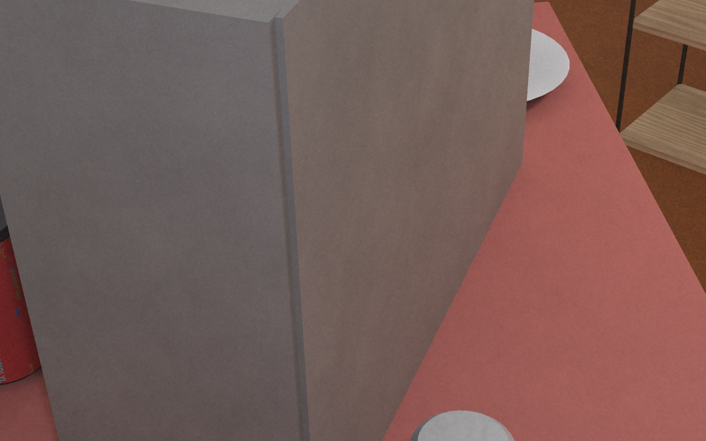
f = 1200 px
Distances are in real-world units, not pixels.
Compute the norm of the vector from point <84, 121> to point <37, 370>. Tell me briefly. The 3D distance between point <84, 121> and point <37, 370> comes to 32.8 centimetres.
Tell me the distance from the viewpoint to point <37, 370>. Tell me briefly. The camera depth at point <37, 370> is 83.2 centimetres.
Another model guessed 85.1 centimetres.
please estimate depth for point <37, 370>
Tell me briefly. The camera depth at point <37, 370> is 83.2 centimetres.
